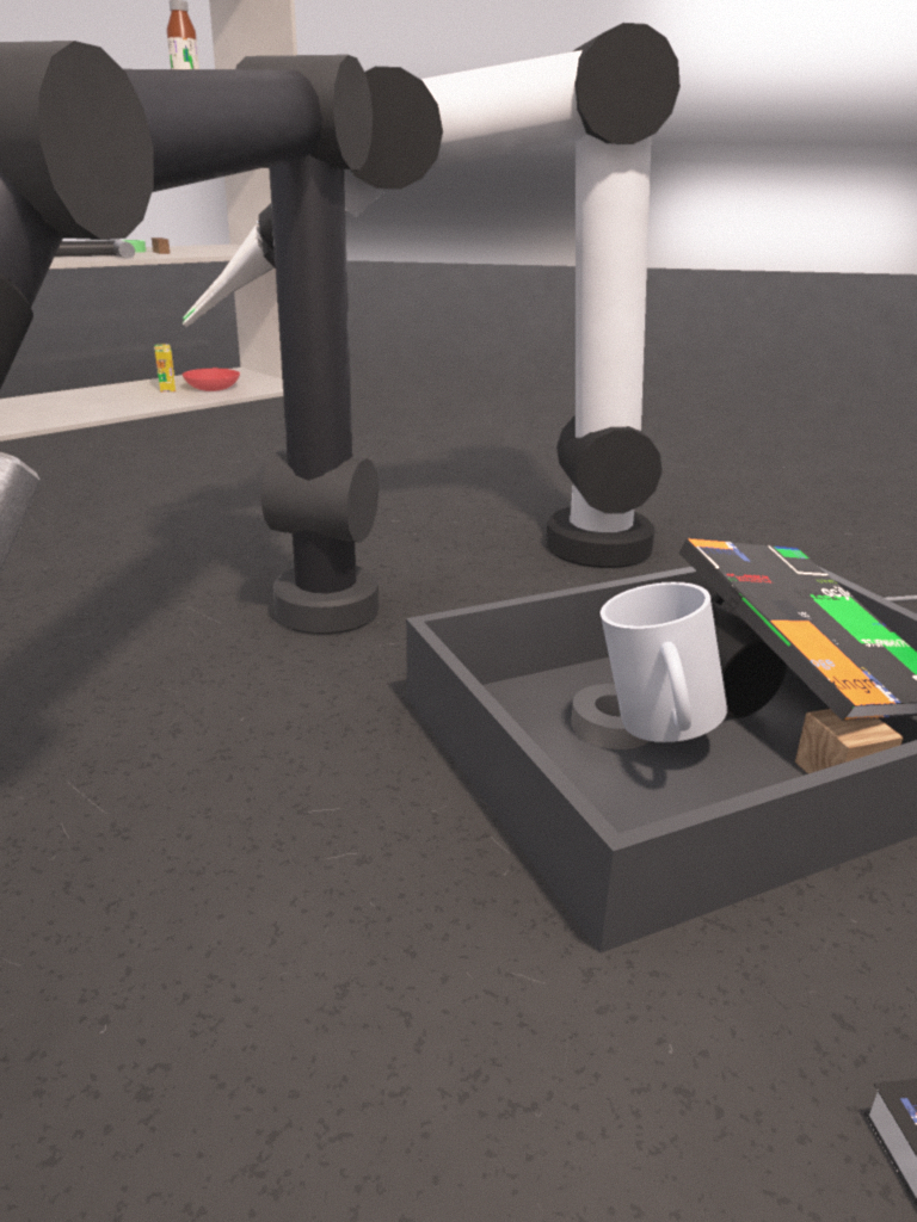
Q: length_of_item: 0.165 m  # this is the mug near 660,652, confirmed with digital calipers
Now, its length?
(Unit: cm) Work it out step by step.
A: Physical size = 16.5 cm, as given
There's nothing to calculate: the length is 16.5 cm.
